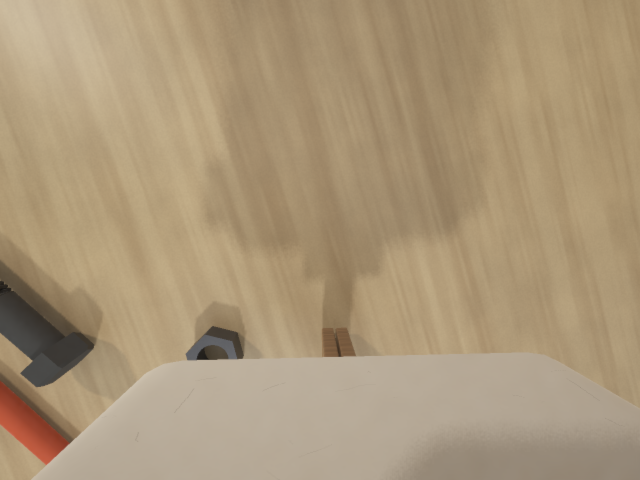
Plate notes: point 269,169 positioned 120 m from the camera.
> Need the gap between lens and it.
Roughly 124 millimeters. The 120 m figure must have the wrong number or unit.
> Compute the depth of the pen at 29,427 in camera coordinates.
about 116 millimeters
